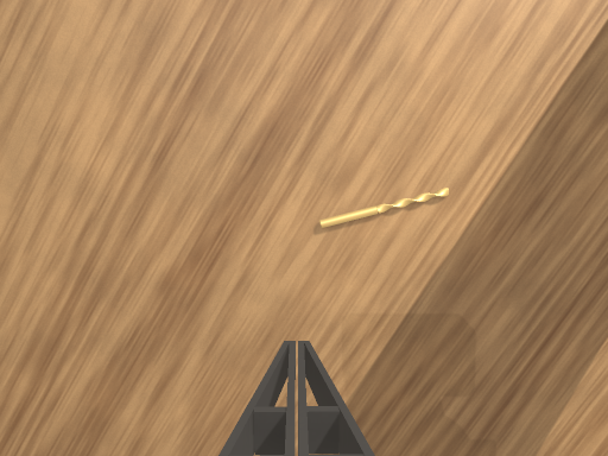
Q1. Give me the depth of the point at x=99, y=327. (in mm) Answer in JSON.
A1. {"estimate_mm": 218}

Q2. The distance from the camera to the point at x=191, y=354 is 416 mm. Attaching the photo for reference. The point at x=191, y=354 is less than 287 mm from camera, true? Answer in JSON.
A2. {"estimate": false}

